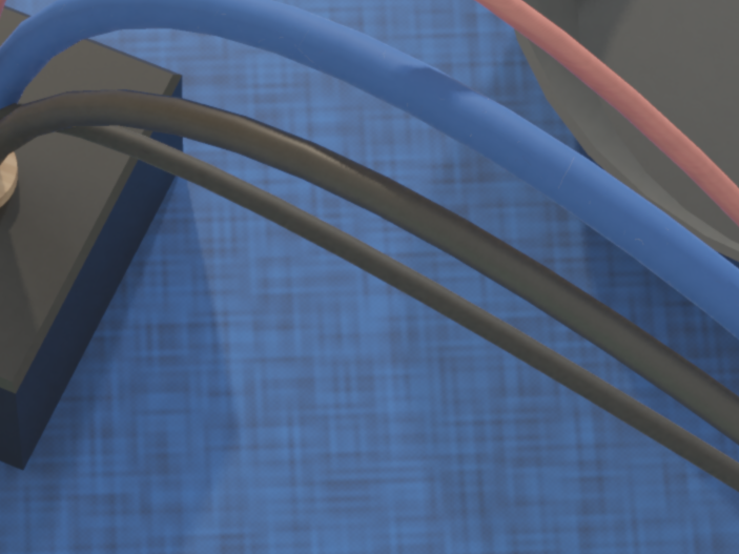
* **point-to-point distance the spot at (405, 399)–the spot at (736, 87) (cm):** 14.3
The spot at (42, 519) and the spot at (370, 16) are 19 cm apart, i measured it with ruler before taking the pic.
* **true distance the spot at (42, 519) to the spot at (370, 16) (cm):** 19
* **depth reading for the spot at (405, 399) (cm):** 115
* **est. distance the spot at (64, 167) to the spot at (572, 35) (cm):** 17
